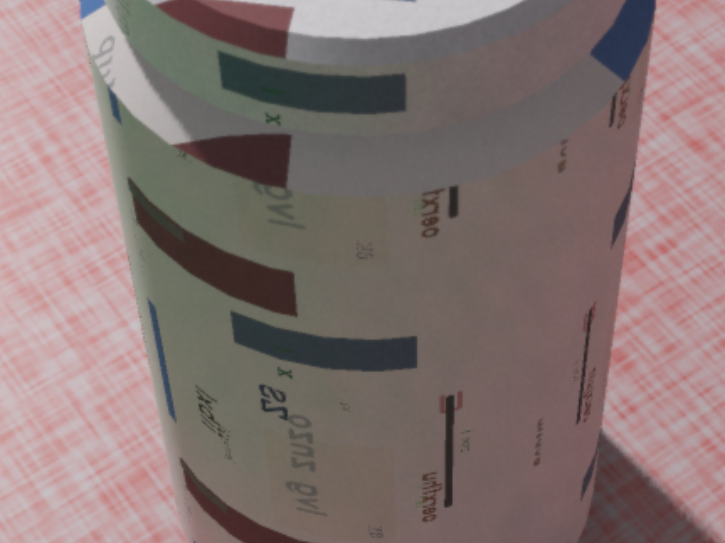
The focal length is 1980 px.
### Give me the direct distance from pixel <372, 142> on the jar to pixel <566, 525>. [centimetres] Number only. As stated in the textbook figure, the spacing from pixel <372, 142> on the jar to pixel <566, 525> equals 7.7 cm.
7.7

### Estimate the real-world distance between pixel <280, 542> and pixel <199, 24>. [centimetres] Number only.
7.3

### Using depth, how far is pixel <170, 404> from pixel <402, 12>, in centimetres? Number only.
6.7

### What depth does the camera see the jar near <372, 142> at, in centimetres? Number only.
15.5

